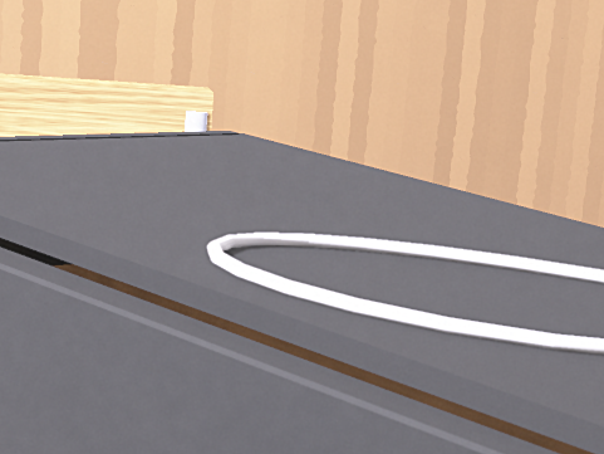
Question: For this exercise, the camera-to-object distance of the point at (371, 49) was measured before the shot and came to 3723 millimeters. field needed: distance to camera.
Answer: 3723 millimeters

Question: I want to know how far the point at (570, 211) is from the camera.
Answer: 3849 millimeters

